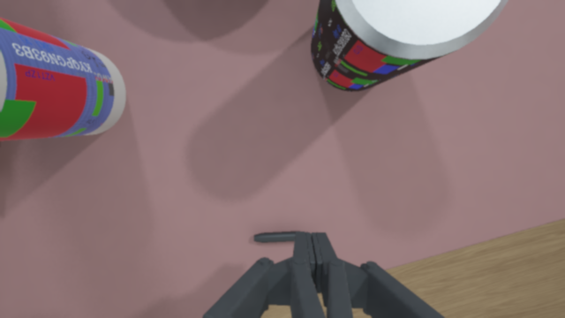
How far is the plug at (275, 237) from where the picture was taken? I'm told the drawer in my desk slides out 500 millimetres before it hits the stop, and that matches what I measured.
229 millimetres
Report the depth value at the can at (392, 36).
98 millimetres
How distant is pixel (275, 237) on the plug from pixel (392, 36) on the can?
176 millimetres
